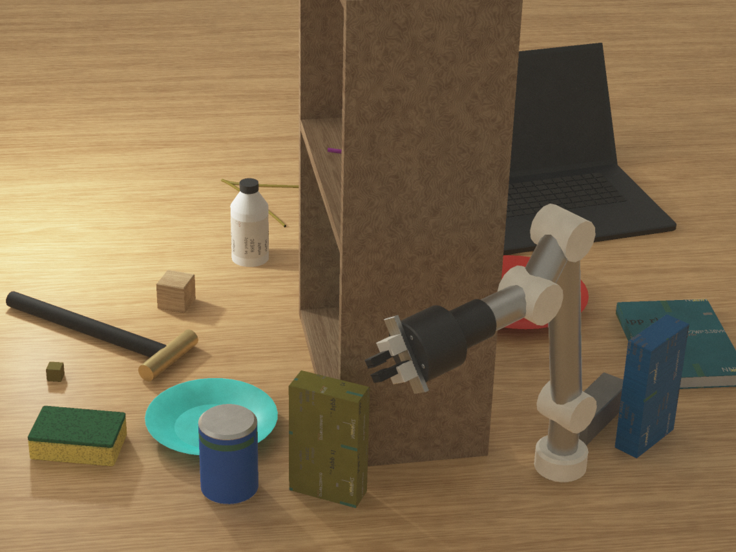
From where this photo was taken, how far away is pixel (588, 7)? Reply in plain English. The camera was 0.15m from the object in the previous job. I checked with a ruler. It's 3.54m away.
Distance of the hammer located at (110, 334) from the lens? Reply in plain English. Its depth is about 2.29m.
